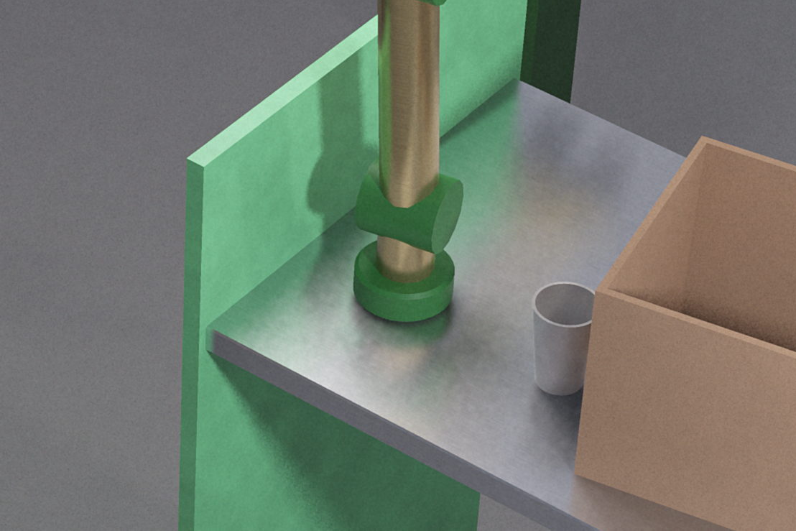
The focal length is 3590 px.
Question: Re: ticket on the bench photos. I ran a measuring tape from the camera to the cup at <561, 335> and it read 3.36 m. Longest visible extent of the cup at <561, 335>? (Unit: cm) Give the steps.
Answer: Distance: about 336.0 cm (from the question)
Endpoints: (552, 393), (565, 281)
Size in the image = sqrt((565 - 552)^2 + (393 - 281)^2) = 113 px
Physical size = distance * size in the image / focal length = 336.0 * 113 / 3590 = 10.6 cm
